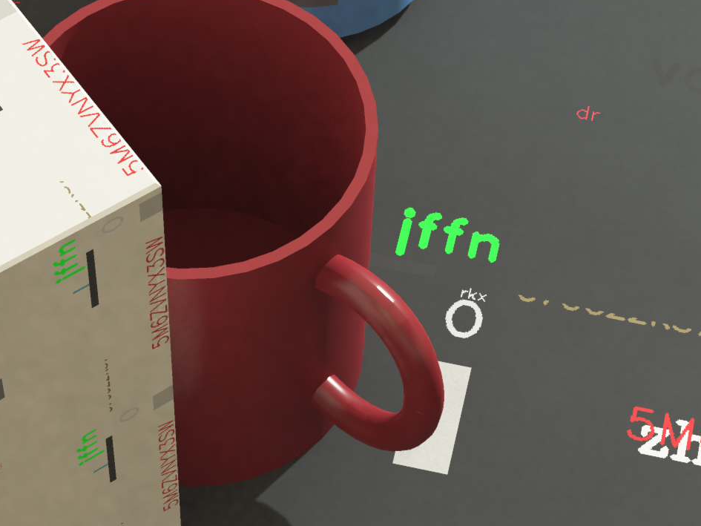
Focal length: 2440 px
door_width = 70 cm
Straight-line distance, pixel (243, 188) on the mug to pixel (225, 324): 11 cm.
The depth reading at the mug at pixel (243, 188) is 68 cm.
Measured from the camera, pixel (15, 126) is 47 cm away.
